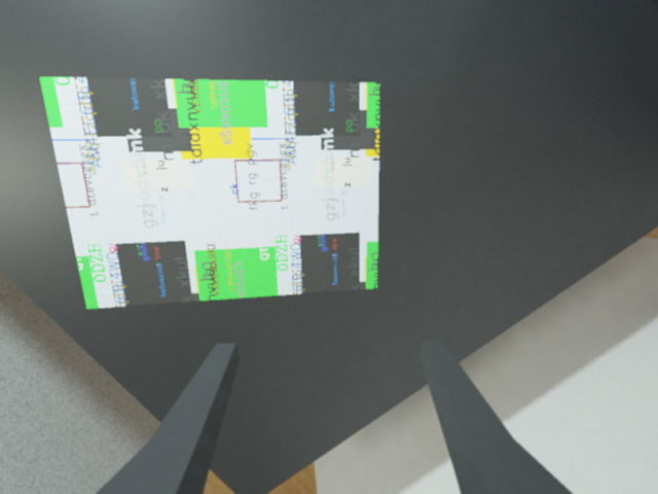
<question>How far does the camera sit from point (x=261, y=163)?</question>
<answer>30.2 centimetres</answer>
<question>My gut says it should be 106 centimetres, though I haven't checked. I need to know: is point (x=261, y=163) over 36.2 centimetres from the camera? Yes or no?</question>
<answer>no</answer>
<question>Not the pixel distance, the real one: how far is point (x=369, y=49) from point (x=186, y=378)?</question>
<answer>38.5 centimetres</answer>
